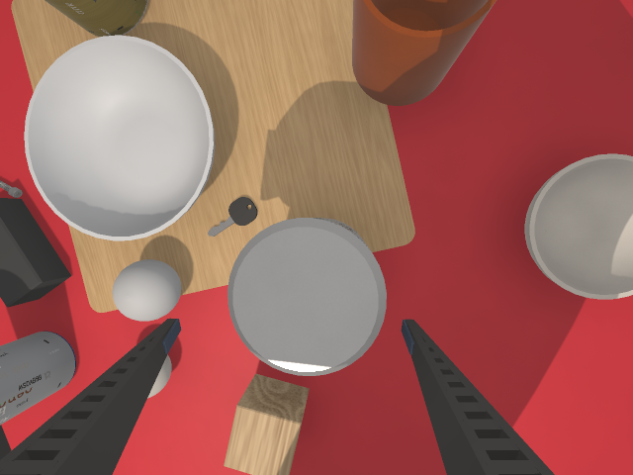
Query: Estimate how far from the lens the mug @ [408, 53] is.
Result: The range from the camera to the mug @ [408, 53] is 16.5cm.
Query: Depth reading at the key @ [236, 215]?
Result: The camera is separated from the key @ [236, 215] by 25.4cm.
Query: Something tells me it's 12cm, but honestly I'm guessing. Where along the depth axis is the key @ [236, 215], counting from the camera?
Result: Seen from the camera, the key @ [236, 215] lies at a depth of 25.4cm.
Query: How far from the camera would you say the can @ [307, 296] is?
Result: Relative to the camera, the can @ [307, 296] sits at a depth of 14.3cm.
